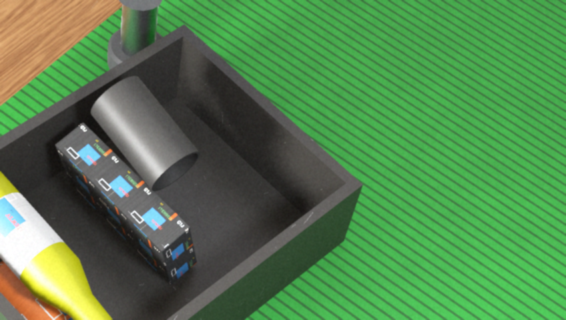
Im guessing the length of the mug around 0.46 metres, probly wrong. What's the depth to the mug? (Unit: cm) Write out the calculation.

True span ≈ 12.7 cm
Endpoints: (109, 88), (180, 176)
Span in pixels = √((180 - 109)² + (176 - 88)²) = 113 px
Focal length ≈ 1240 px
Distance = focal length · true span / span in pixels = 1240 · 12.7 / 113 = 139.4 cm
